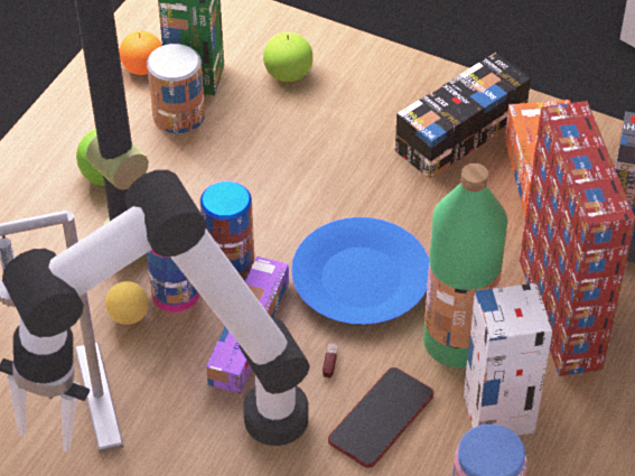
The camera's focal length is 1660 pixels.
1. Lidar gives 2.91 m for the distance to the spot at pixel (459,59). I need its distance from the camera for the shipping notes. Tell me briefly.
The spot at pixel (459,59) has a depth from the camera of 2.91 m.
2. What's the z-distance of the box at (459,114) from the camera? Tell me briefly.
The camera is separated from the box at (459,114) by 1.95 m.
